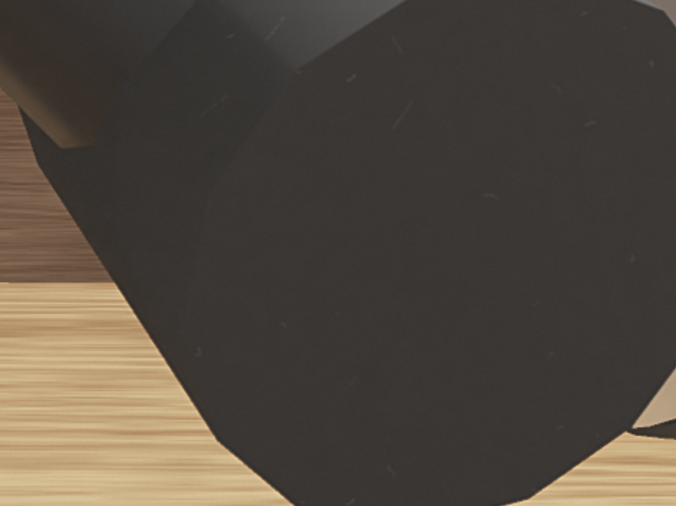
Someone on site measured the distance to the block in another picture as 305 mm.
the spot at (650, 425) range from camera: 396 mm
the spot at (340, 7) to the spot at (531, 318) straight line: 50 mm
